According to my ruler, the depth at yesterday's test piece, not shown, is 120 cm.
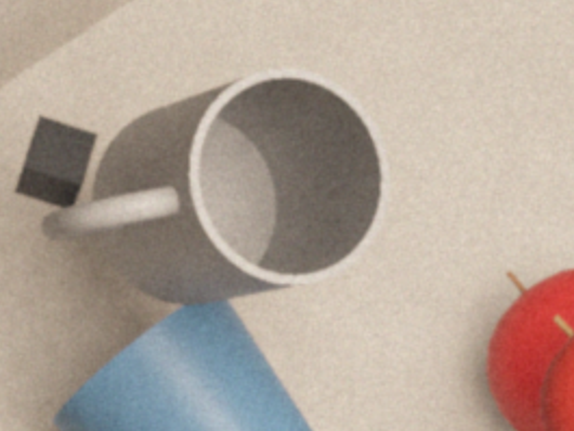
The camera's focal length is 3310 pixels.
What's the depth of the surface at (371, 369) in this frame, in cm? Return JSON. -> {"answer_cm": 130}
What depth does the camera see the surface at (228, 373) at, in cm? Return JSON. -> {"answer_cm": 120}
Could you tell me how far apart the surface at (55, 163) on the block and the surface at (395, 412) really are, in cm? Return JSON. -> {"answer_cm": 22}
